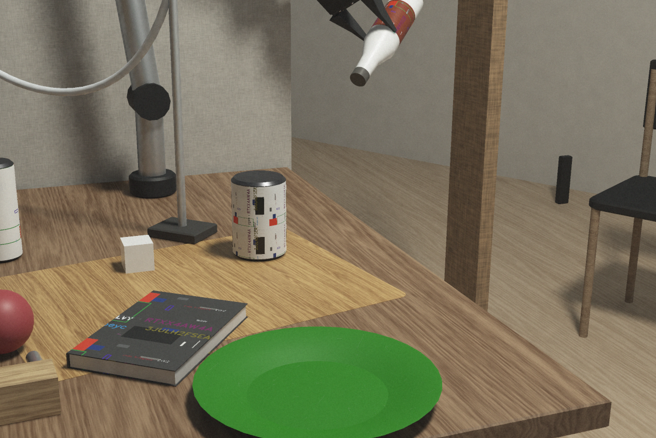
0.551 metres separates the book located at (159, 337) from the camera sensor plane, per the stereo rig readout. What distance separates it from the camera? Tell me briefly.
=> That's 0.551 metres.
